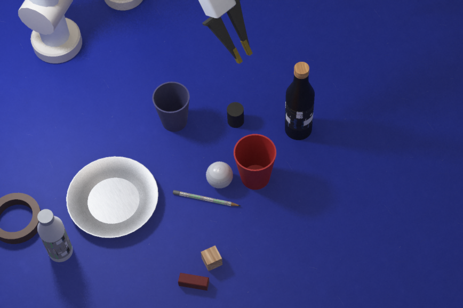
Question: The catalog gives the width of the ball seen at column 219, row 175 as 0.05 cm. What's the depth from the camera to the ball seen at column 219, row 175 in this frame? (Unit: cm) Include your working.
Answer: 0.05 cm can't be right, so I'll go by the picture.
True size ≈ 5.4 cm
Edge pixels: (210, 184), (228, 165)
Size in pixels = √((228 − 210)² + (184 − 165)²) = 26 px
Focal length ≈ 990 px
Distance = focal length × true size / size in pixels = 990 × 5.4 / 26 = 205.6 cm
